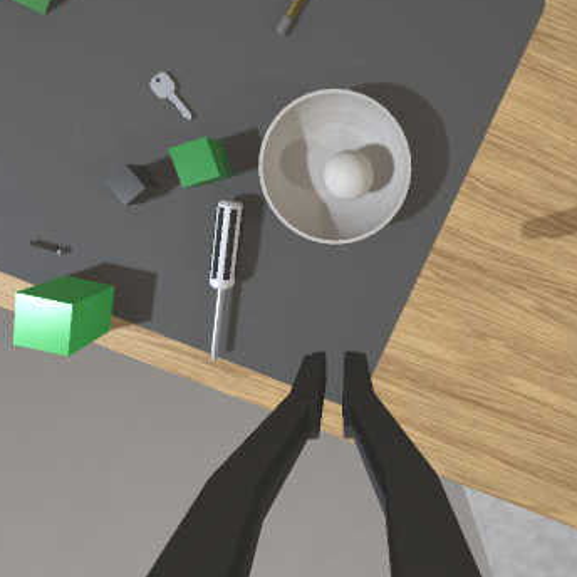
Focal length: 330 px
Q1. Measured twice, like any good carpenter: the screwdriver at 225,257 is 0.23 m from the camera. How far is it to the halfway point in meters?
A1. 0.115

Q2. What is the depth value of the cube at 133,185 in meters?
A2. 0.224

